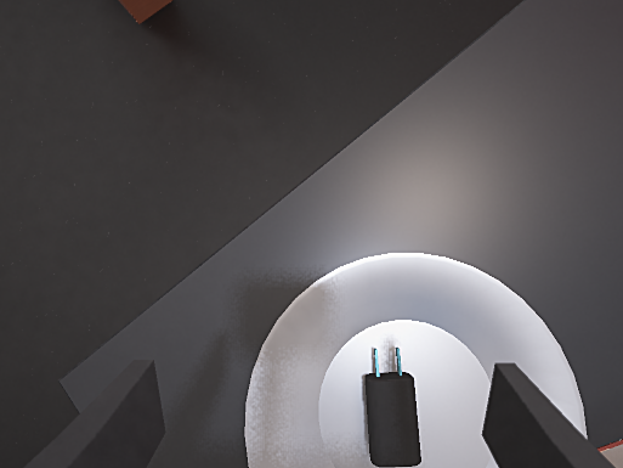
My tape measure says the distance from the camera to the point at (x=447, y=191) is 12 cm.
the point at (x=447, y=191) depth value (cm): 12
